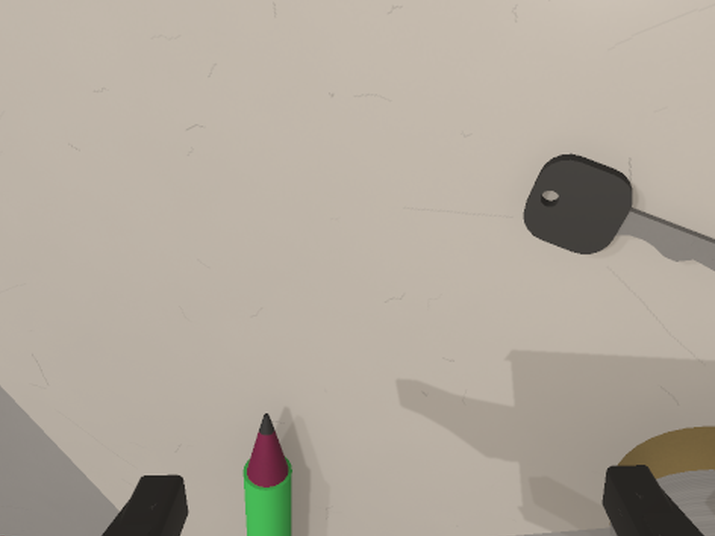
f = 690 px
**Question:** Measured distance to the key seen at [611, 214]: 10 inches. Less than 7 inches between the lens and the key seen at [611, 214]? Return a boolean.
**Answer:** false

